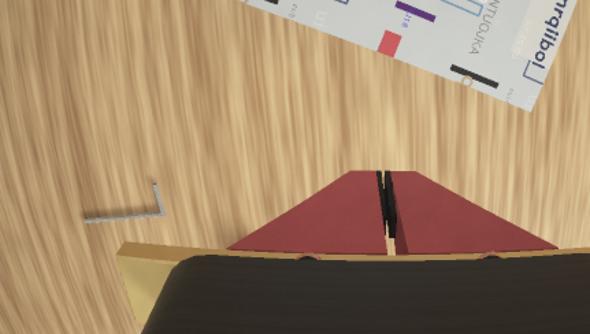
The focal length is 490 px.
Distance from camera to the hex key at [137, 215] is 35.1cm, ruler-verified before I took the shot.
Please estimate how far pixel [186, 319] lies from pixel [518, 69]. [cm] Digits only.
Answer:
26.1
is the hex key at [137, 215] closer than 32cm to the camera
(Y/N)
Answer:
N.
